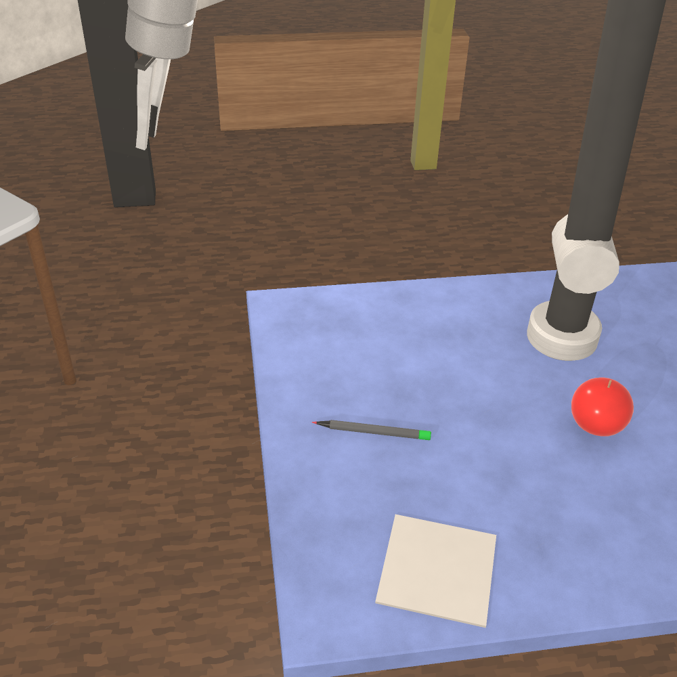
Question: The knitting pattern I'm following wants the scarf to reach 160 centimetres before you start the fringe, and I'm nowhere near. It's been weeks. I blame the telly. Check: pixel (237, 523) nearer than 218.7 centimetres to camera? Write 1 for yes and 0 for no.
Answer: 1

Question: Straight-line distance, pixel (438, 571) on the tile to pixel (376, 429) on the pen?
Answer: 19.8 centimetres

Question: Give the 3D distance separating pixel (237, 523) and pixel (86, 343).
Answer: 67.6 centimetres

